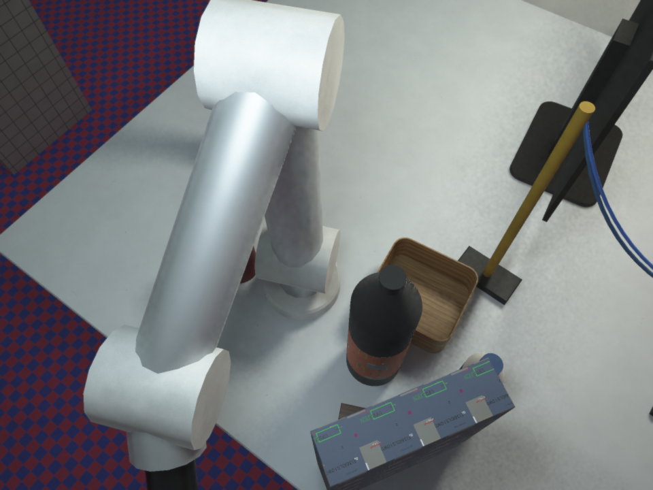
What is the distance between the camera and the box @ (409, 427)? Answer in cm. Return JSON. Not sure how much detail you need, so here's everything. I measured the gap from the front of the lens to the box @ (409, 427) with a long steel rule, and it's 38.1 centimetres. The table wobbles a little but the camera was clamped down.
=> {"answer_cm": 38.1}
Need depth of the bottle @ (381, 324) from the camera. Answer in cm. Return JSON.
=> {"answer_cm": 44.8}
